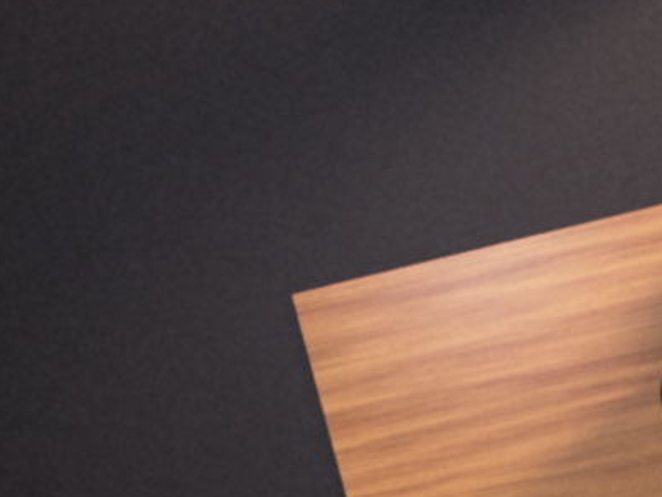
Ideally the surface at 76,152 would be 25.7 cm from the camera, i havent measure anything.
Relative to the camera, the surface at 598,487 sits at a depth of 27.8 cm.
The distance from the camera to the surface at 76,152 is 29.7 cm.
